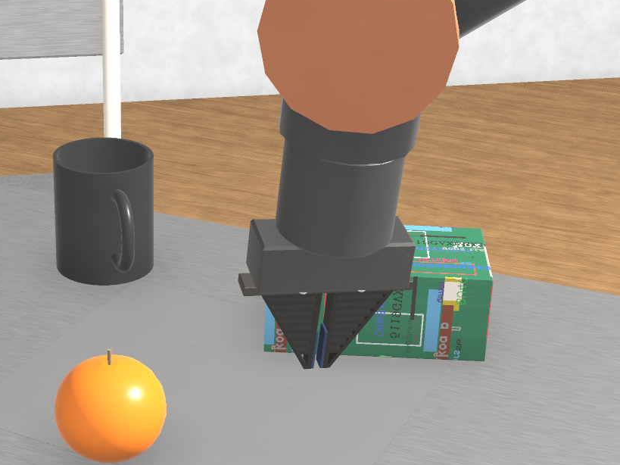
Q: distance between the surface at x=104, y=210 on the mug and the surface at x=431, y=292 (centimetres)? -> Taking depth into account, the surface at x=104, y=210 on the mug and the surface at x=431, y=292 are 26.5 centimetres apart.
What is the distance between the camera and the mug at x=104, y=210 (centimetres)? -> Relative to the camera, the mug at x=104, y=210 sits at a depth of 111 centimetres.
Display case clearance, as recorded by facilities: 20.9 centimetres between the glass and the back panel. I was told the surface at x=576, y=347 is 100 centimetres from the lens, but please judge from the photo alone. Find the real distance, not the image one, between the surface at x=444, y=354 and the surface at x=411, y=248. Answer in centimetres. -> Measured in 3D, the distance from the surface at x=444, y=354 to the surface at x=411, y=248 is 26.3 centimetres.
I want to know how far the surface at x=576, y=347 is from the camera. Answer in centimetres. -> The surface at x=576, y=347 has a depth from the camera of 107.9 centimetres.
